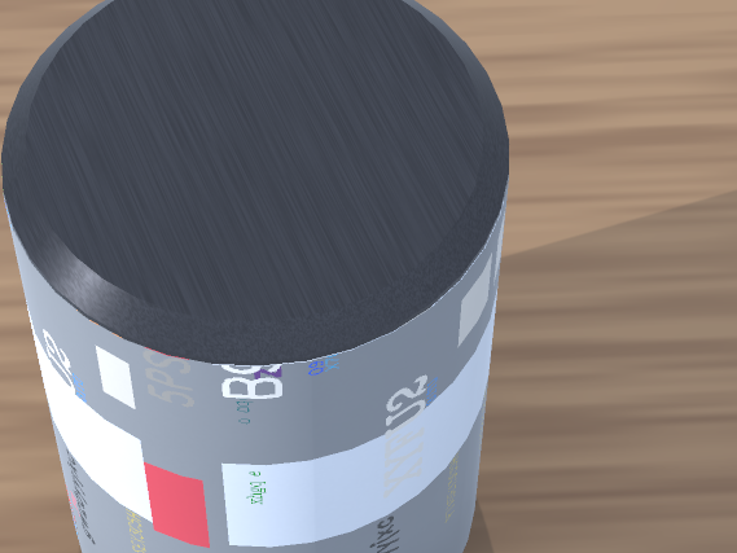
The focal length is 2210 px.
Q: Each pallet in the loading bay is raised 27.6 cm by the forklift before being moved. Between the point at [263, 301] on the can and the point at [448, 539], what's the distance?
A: Around 9.3 cm
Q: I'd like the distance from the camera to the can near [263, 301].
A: Around 30.2 cm
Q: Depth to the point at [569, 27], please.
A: Around 47.4 cm
